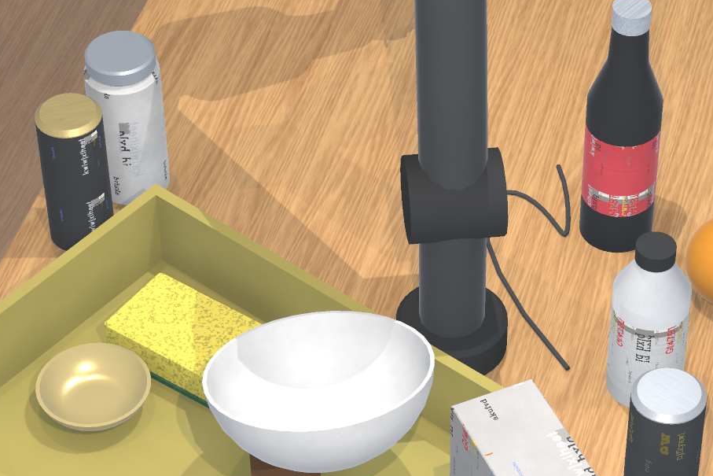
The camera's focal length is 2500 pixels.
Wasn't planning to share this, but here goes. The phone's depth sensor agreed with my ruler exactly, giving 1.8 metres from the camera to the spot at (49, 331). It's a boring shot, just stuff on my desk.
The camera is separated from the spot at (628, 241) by 1.9 metres.
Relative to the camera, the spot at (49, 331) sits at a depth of 1.8 metres.
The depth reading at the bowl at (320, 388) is 1.7 metres.
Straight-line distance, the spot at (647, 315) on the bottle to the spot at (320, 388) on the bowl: 0.2 metres.
